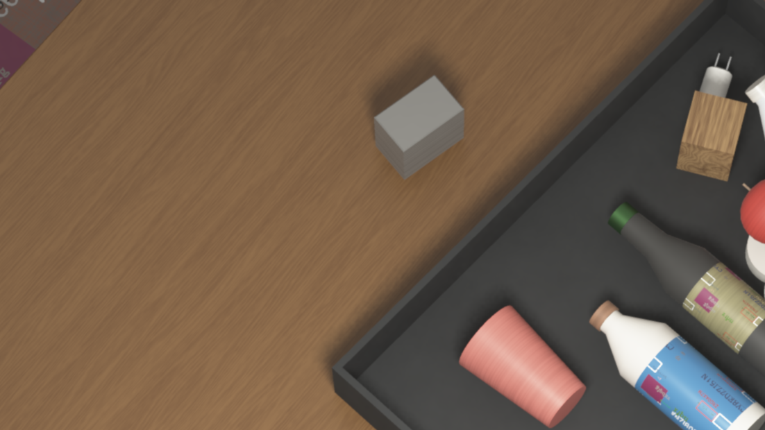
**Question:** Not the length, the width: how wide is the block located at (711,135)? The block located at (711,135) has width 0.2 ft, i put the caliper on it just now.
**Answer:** 0.2 ft

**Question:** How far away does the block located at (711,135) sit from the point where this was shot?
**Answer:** 10.4 ft

